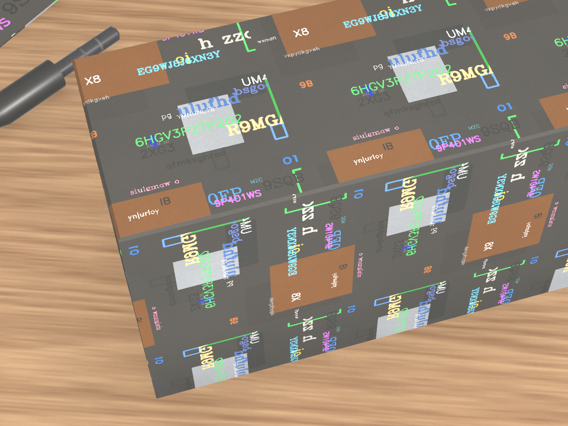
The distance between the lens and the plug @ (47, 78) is 42.9 centimetres.
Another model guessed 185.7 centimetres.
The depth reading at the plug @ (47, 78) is 42.9 centimetres.
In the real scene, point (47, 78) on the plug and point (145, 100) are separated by 12.5 centimetres, point to point.
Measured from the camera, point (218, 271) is 31.5 centimetres away.
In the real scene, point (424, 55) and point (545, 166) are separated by 4.6 centimetres, point to point.
